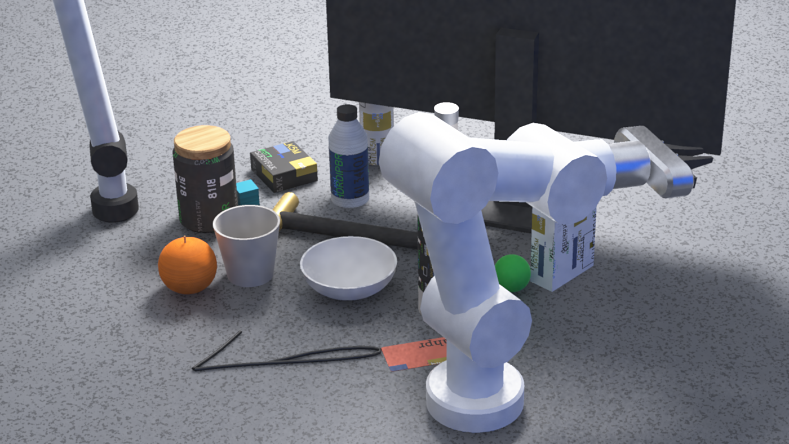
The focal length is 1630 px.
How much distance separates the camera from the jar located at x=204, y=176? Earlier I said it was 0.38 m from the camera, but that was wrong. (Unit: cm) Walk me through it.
True span ≈ 8.6 cm
Opposite edges: (175, 181), (235, 176)
Span in the image = √((235 - 175)² + (181 - 176)²) = 60 px
Depth = focal length · true span / span in the image = 1630 · 8.6 / 60 = 233.6 cm
